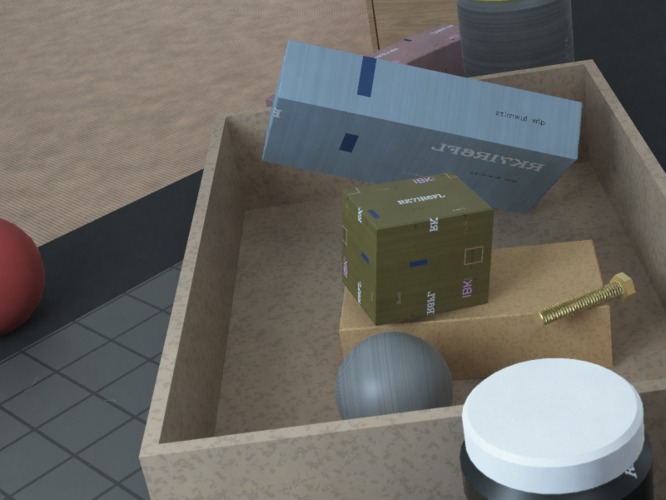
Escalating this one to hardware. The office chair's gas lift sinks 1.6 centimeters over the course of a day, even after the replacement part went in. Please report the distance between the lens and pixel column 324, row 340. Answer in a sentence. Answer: That's 66 centimeters.
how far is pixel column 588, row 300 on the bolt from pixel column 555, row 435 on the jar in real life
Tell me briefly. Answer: About 19.9 centimeters.
